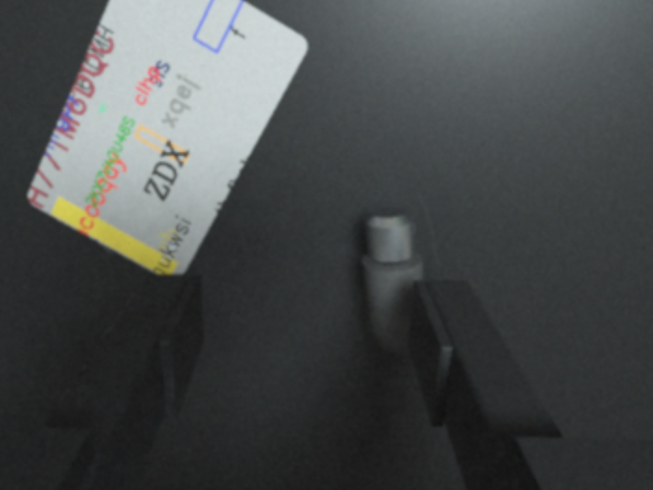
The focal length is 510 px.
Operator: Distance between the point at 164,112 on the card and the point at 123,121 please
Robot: approximately 1.3 centimetres
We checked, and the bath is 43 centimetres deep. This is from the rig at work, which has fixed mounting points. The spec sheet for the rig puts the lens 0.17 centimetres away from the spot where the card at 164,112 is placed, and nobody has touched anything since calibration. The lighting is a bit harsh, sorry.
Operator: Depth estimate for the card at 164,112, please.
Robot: I think there's been a mix-up: it looks like 14.2 centimetres, not 0.17 centimetres.
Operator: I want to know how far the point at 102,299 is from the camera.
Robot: approximately 16.7 centimetres
